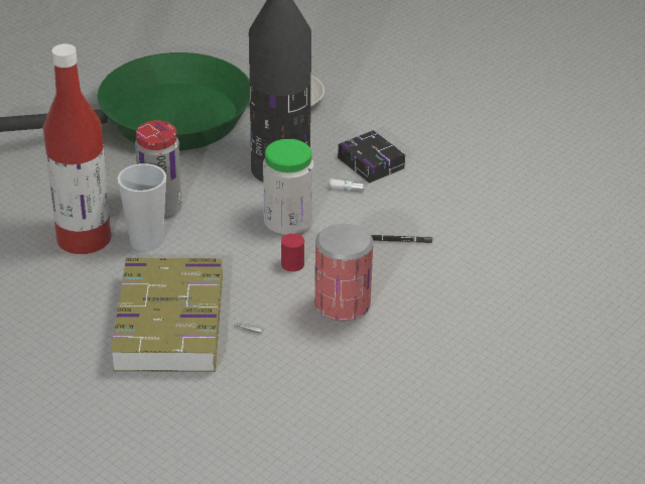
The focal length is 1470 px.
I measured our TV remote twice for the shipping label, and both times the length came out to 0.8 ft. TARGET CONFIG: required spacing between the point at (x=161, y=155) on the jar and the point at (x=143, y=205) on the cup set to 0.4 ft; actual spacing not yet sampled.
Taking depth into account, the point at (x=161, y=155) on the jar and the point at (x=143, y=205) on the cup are 0.3 ft apart.
